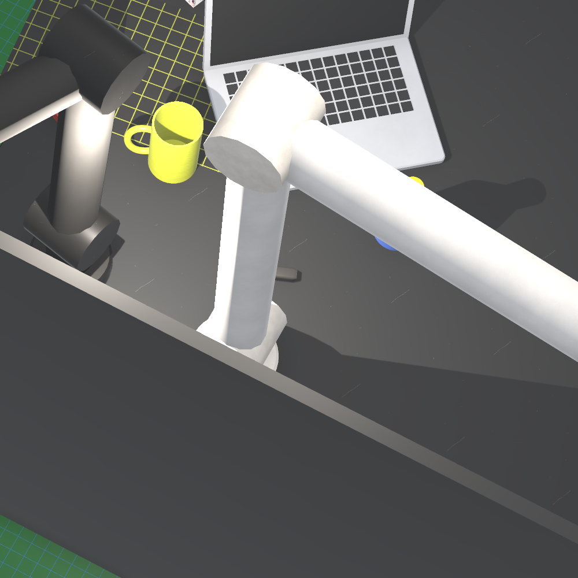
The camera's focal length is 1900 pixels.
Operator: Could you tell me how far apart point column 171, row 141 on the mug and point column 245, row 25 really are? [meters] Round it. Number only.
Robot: 0.2
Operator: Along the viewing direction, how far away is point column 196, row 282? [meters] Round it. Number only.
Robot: 2.7
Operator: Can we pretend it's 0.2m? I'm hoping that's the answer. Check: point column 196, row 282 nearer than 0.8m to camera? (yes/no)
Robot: no
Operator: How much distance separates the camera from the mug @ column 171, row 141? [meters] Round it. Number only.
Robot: 2.7
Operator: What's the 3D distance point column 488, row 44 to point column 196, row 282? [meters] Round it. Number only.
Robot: 0.6
